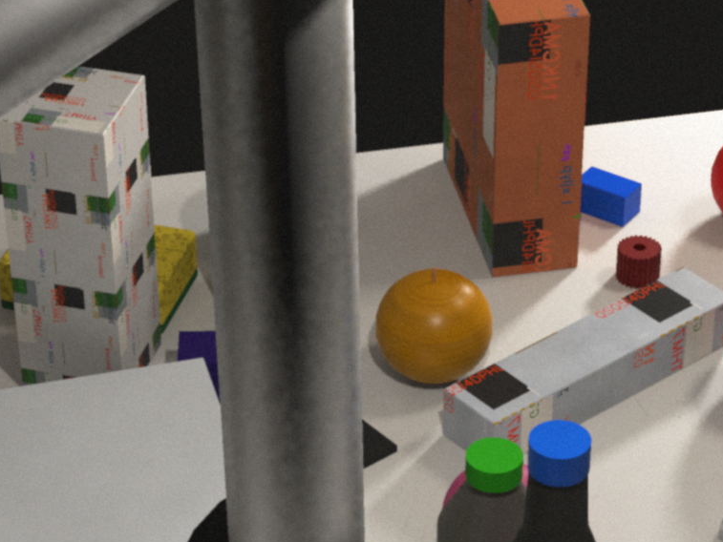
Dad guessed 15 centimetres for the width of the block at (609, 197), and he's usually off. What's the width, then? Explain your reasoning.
Depth ≈ 182.3 cm
Endpoints: (582, 187), (640, 207)
Size in pixels = sqrt((640 - 582)^2 + (207 - 187)^2) = 61 px
Focal length ≈ 2660 px
Actual size = depth * size in pixels / focal length = 182.3 * 61 / 2660 = 4.2 cm
